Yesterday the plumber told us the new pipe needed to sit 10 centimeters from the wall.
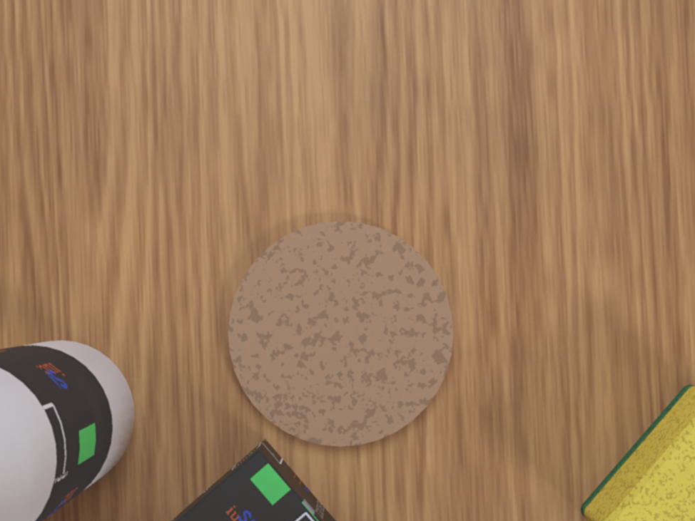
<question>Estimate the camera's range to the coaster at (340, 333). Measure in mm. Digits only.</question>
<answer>433</answer>
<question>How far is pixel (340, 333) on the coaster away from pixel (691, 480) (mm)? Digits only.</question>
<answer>143</answer>
